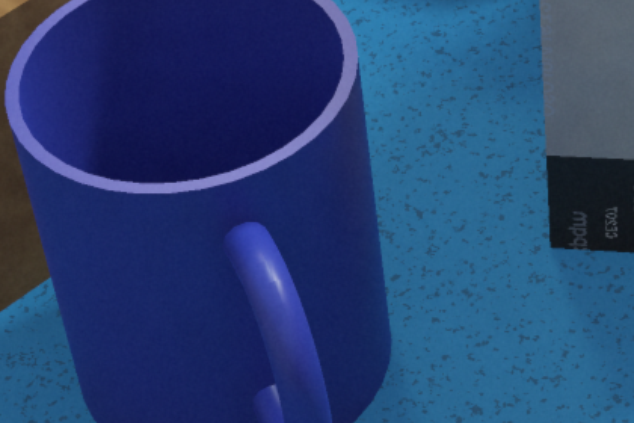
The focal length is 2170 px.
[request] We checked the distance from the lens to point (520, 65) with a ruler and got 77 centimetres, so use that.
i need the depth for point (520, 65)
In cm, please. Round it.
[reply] That's given as 77 centimetres.
